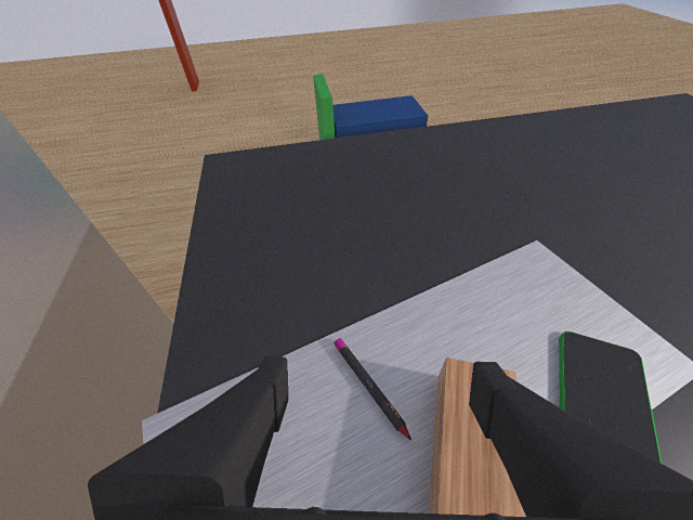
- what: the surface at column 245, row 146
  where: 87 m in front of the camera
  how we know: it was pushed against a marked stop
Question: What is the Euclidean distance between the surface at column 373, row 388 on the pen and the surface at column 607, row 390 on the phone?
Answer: 9 inches

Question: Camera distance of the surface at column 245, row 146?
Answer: It looks closer to 86.6 inches, so I'd double-check that 87 m.

